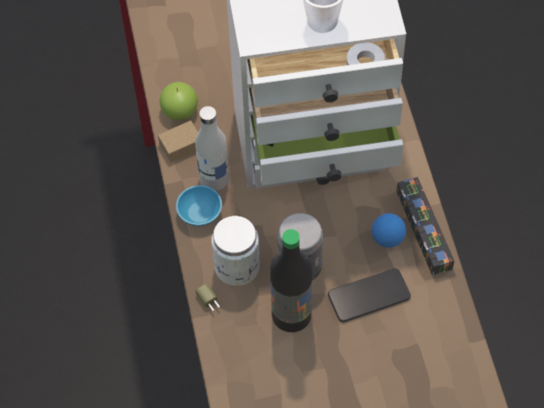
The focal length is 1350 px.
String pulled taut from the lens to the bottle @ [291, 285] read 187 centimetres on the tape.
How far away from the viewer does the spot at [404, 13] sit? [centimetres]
324 centimetres
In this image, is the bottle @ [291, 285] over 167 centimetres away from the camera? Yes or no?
yes
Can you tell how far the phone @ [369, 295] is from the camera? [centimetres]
202 centimetres
